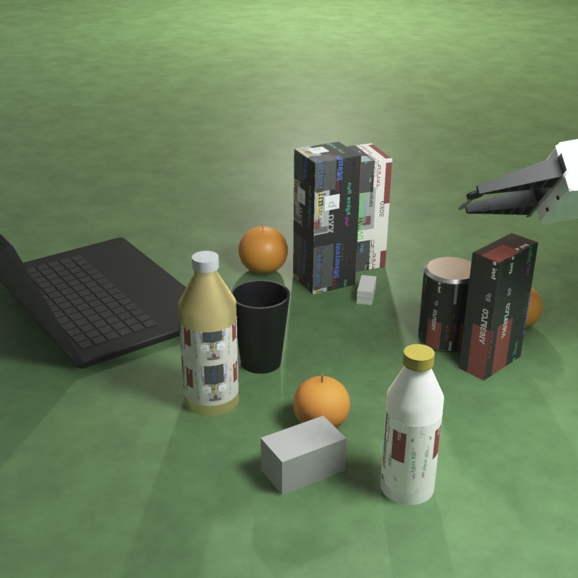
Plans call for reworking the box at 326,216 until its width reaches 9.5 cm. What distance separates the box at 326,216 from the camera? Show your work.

Real size ≈ 9.6 cm
Opposite edges: (294, 217), (358, 218)
Size in pixels = √((358 - 294)² + (218 - 217)²) = 64 px
Focal length ≈ 880 px
Distance from the camera = focal length × real size / size in pixels = 880 × 9.6 / 64 = 132.0 cm
